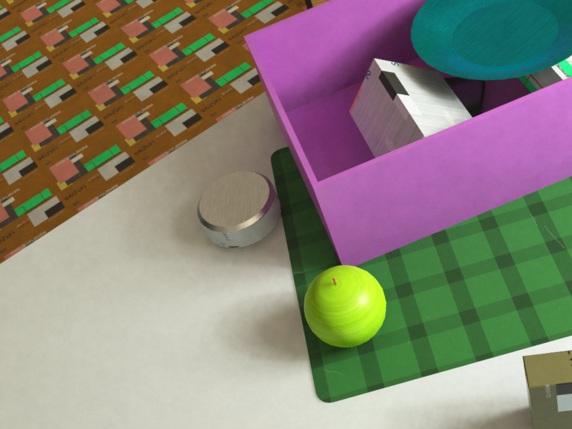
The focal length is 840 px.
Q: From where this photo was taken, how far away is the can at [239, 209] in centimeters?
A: The can at [239, 209] is at a depth of 86.4 cm.
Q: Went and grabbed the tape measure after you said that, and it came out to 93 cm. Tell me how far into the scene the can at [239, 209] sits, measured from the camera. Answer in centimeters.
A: The distance from the camera to the can at [239, 209] is 93 cm.
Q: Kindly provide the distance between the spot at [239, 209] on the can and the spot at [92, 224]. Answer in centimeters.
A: Measured in 3D, the distance from the spot at [239, 209] on the can to the spot at [92, 224] is 21.9 cm.
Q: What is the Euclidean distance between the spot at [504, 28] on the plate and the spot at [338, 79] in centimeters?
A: Straight-line distance, the spot at [504, 28] on the plate to the spot at [338, 79]: 22.3 cm.
